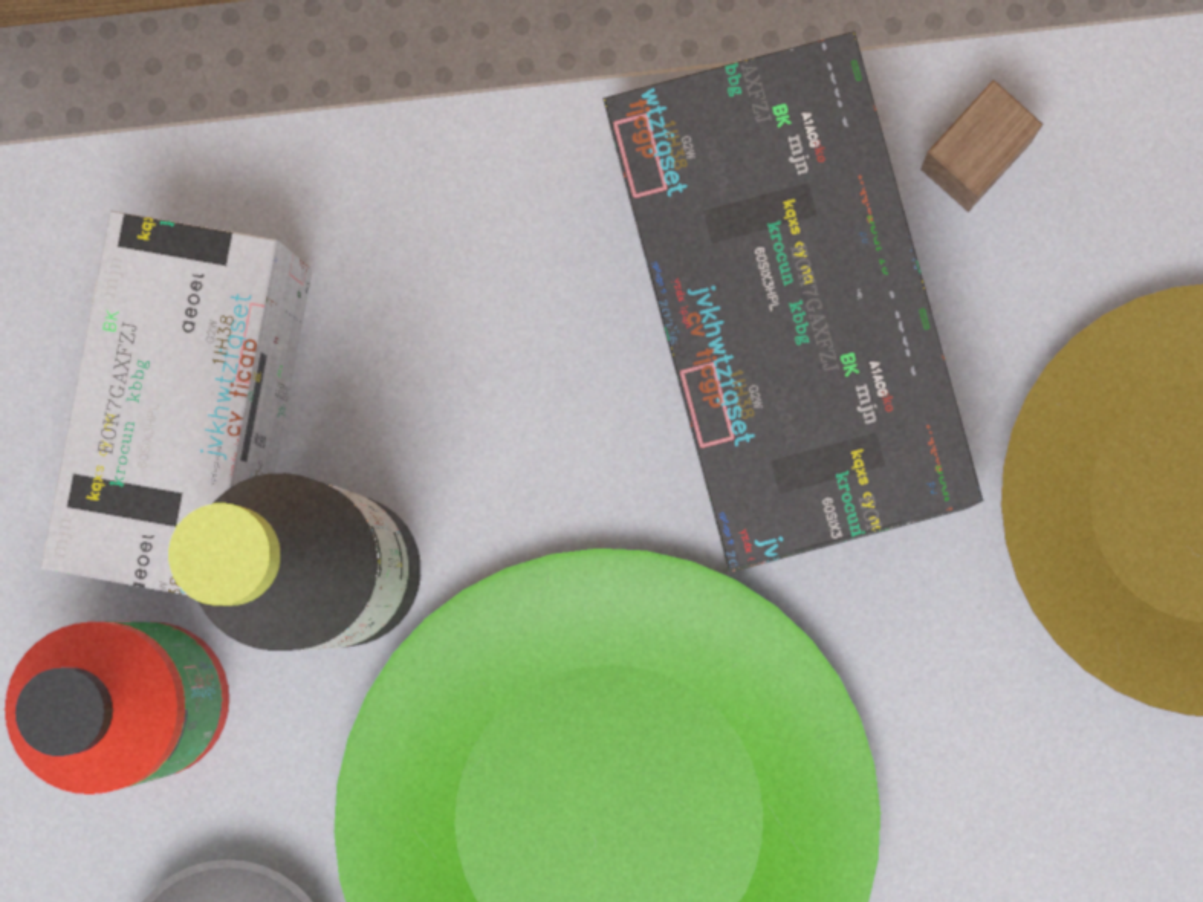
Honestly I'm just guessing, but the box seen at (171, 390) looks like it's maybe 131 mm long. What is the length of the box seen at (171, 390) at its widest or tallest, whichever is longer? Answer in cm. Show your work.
Distance from the camera ≈ 86.1 cm
Opposite edges: (144, 586), (213, 229)
Size in the image = √((213 - 144)² + (586 - 229)²) = 364 px
Focal length ≈ 2380 px
True size = distance from the camera · size in the image / focal length = 86.1 · 364 / 2380 = 13.2 cm
